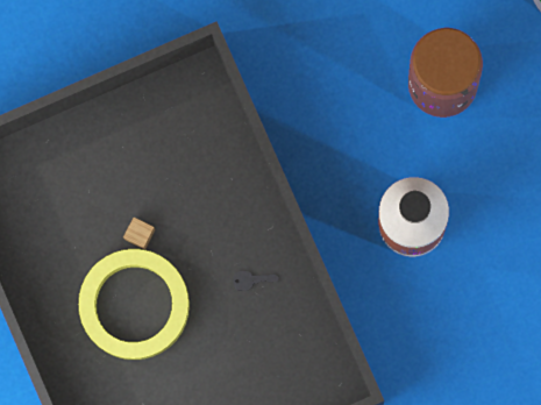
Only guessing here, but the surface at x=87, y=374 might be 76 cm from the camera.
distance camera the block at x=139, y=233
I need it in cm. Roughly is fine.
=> 324 cm.
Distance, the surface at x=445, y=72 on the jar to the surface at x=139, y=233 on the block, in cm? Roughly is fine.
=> 35 cm.
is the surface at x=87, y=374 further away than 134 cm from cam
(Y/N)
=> Y.
